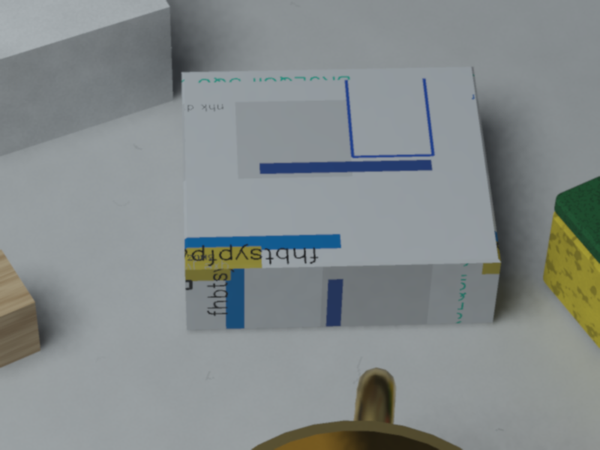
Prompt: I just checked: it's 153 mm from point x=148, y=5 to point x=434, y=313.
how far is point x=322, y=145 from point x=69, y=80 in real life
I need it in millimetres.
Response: It comes to 98 mm.

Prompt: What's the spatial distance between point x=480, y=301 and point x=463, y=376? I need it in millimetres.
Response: Straight line: 26 mm.

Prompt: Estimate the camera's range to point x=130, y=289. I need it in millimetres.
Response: The camera is 758 mm from point x=130, y=289.

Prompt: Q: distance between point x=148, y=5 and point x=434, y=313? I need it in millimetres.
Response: Straight line: 153 mm.

